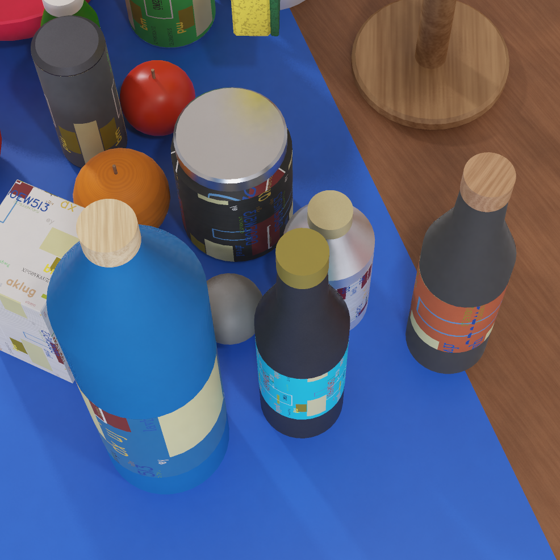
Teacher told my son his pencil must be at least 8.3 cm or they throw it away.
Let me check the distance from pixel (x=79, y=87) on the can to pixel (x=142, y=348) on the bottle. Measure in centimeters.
30 cm

